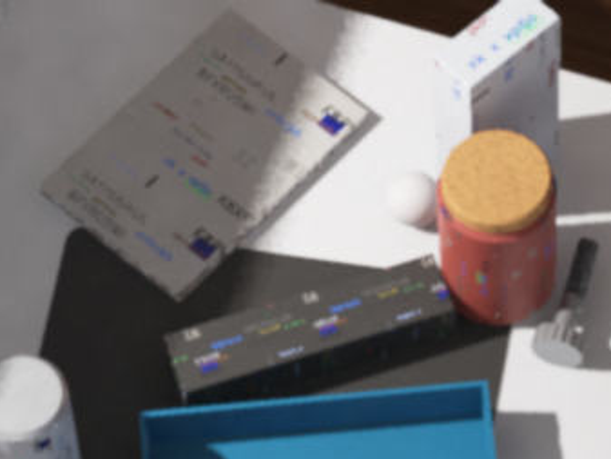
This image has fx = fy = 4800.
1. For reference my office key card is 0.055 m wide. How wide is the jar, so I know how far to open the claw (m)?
0.08
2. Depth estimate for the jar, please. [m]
3.27
